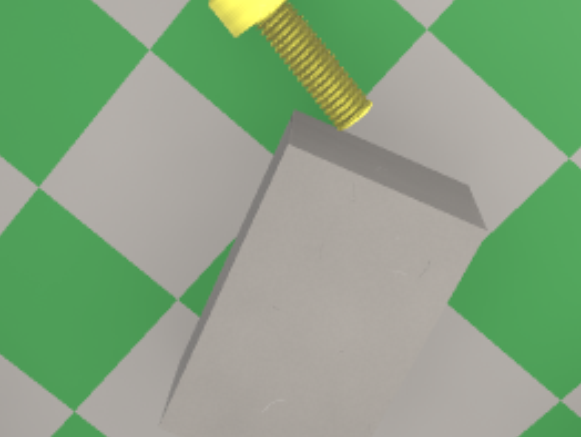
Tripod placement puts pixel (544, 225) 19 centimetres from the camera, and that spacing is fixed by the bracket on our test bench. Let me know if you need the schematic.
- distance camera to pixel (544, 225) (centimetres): 19
